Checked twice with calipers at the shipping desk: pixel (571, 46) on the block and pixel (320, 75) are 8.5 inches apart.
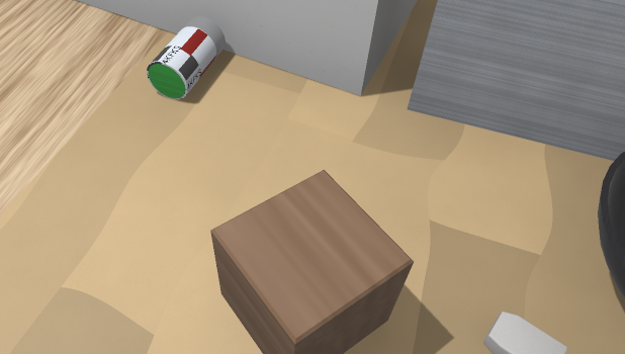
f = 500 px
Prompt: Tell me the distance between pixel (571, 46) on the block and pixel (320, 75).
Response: 8.5 inches

